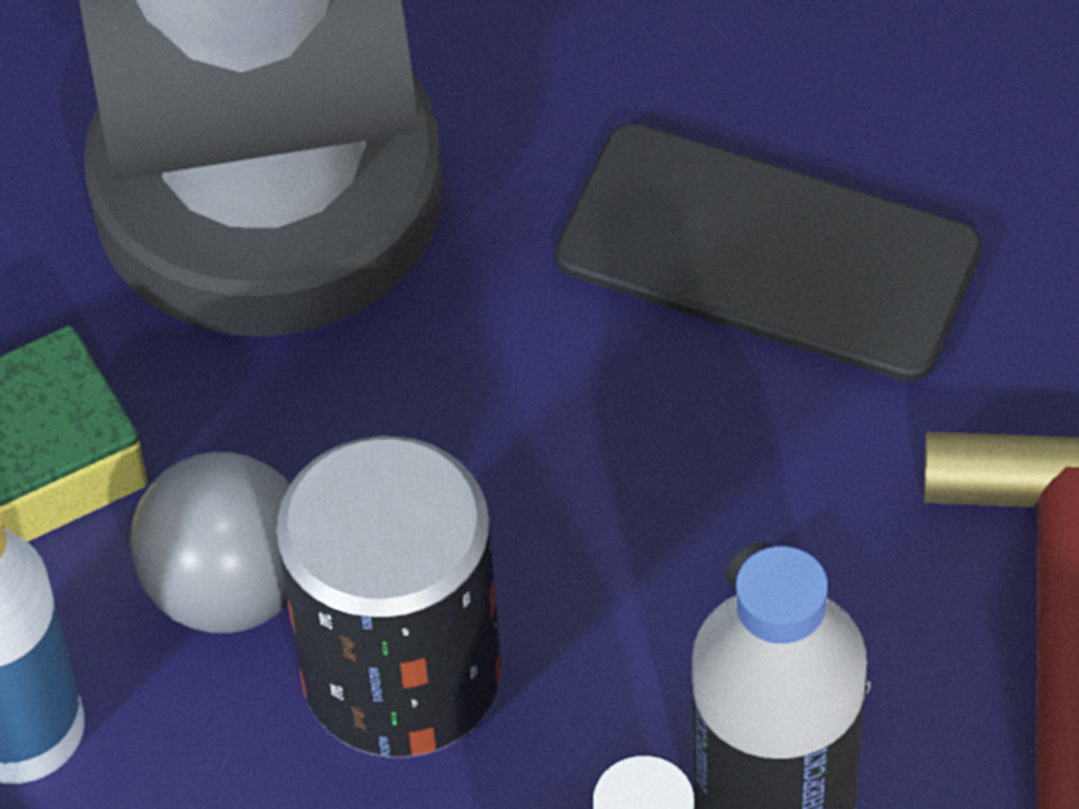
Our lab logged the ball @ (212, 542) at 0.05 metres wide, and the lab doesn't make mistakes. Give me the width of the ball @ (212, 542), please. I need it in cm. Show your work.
True size: about 5.0 cm (given)
There's nothing to calculate: the width is 5.0 cm.
